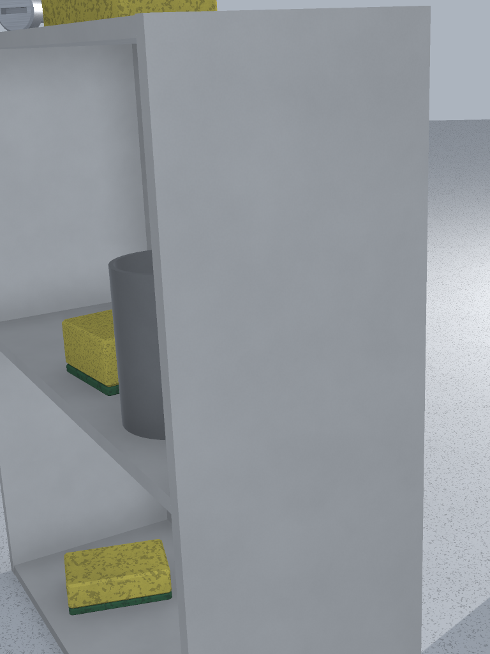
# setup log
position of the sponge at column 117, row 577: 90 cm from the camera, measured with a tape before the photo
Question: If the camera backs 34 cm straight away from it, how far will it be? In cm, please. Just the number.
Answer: 124

